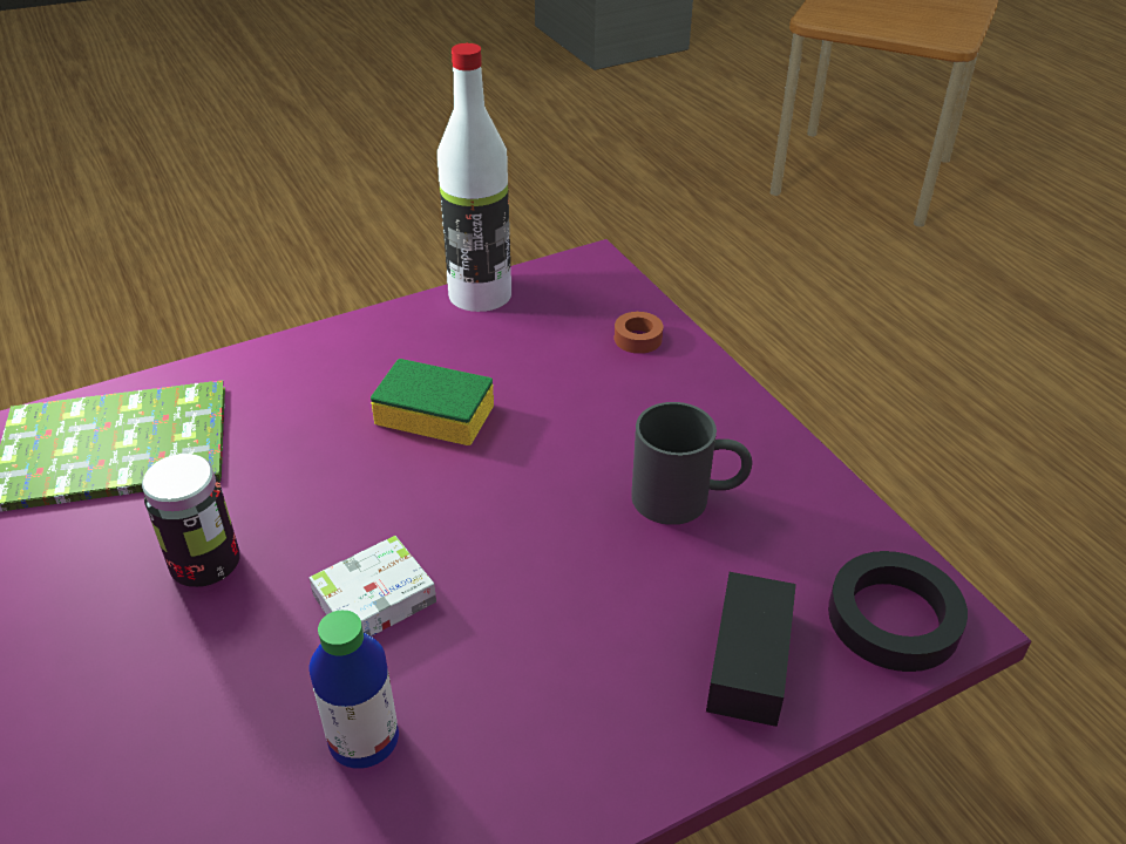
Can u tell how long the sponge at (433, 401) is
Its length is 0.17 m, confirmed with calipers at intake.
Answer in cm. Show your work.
Actual size = 17.0 cm (your figure)
Answer: 17.0 cm
